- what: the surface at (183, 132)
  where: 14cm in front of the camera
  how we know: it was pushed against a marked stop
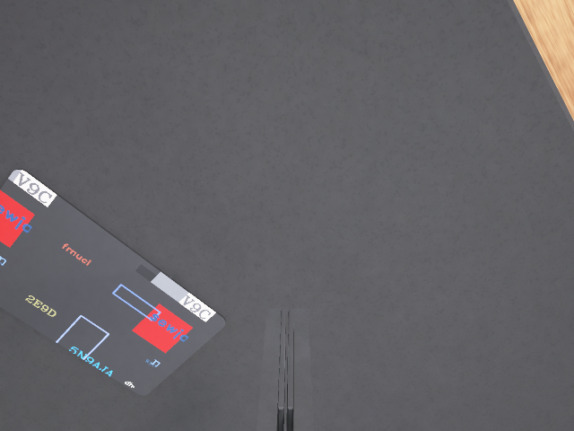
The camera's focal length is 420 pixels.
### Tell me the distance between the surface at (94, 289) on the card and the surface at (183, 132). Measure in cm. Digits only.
7.5

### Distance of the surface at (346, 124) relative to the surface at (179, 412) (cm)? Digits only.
15.1

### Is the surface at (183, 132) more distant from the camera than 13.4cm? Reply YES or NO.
YES

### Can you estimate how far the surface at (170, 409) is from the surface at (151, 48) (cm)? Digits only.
15.5

